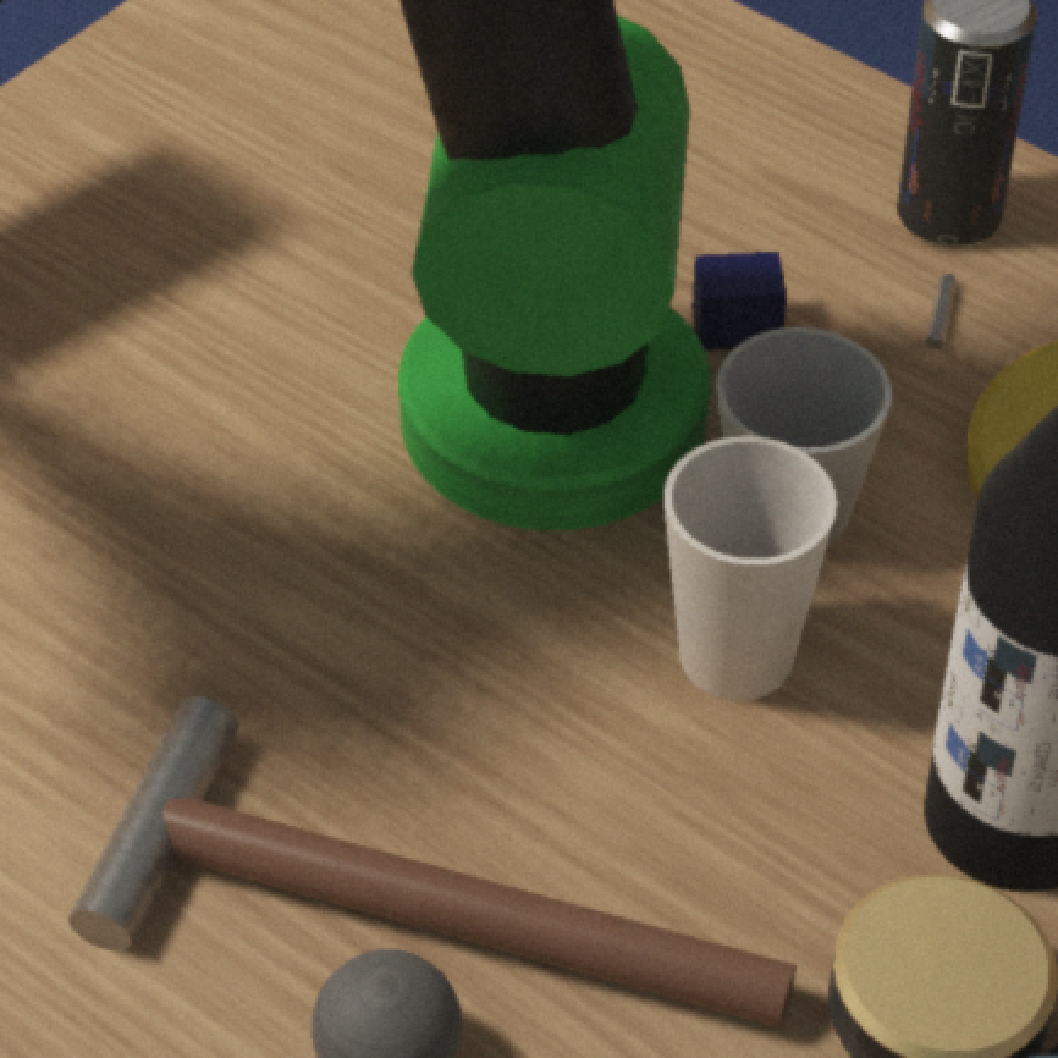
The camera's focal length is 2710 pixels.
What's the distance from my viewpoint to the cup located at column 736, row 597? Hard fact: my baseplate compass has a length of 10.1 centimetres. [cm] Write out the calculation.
Actual size ≈ 5.8 cm
Edge pixels: (673, 569), (817, 569)
Size in pixels = 817 - 673 = 144 px
Depth = focal length × actual size / size in pixels = 2710 × 5.8 / 144 = 109.2 cm
